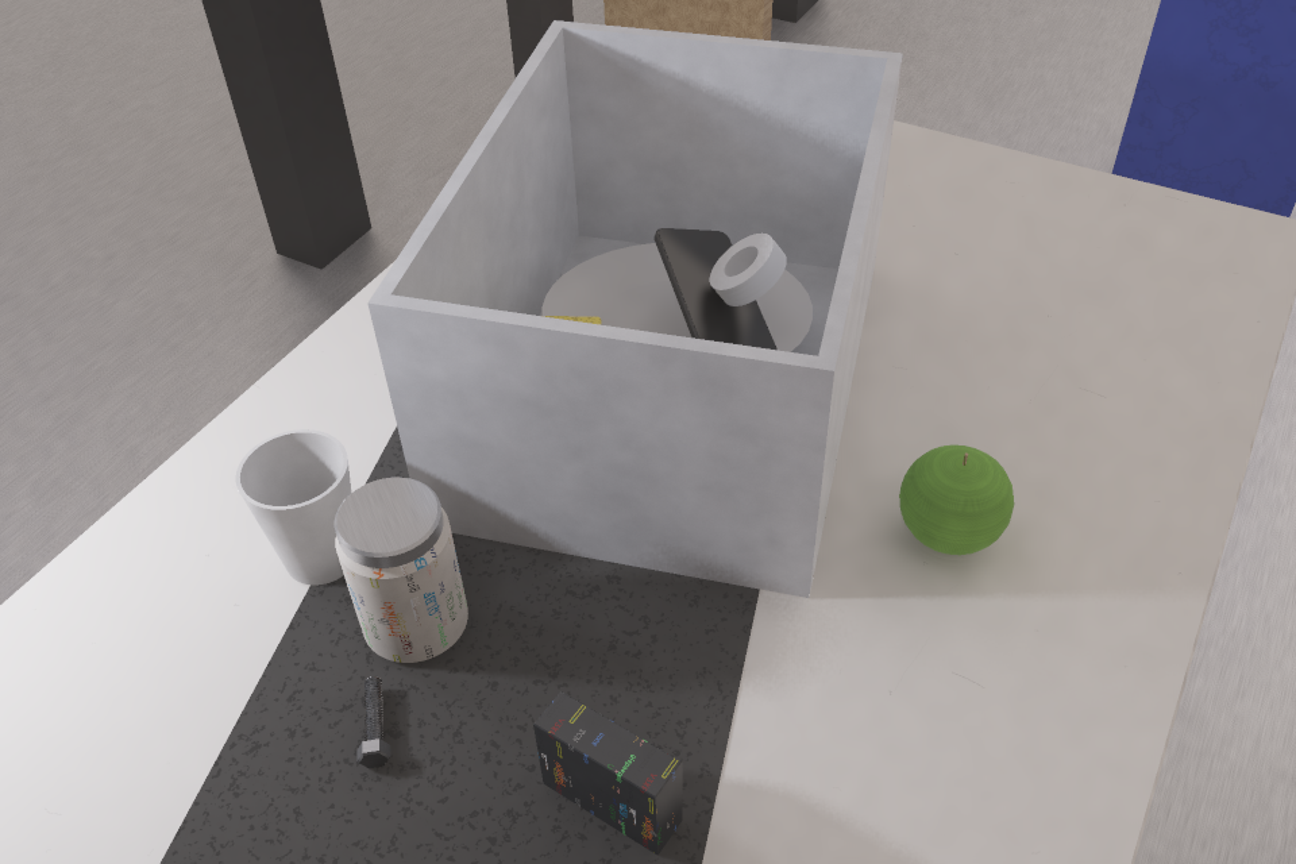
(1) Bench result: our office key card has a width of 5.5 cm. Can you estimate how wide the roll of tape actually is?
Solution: around 5.9 cm
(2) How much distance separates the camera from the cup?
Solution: around 89.2 cm
